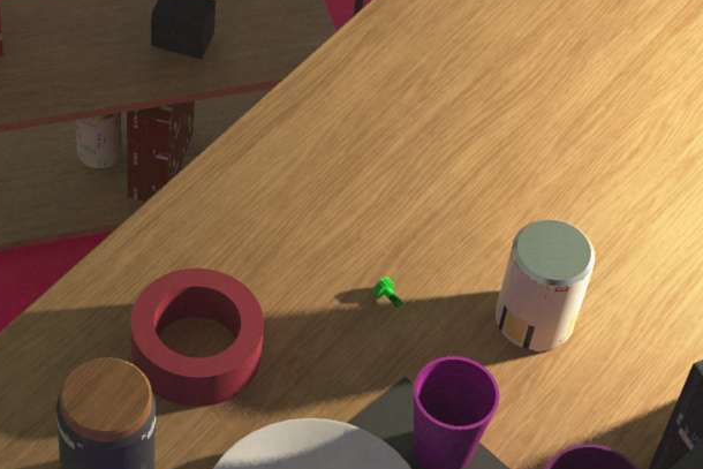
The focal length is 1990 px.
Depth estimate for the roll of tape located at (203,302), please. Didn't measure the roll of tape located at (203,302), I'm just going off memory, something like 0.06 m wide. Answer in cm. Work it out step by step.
Physical span ≈ 11.3 cm
Edges: (131, 337), (262, 337)
Apparent span = 262 - 131 = 131 px
Depth = focal length × physical span / apparent span = 1990 × 11.3 / 131 = 171.7 cm
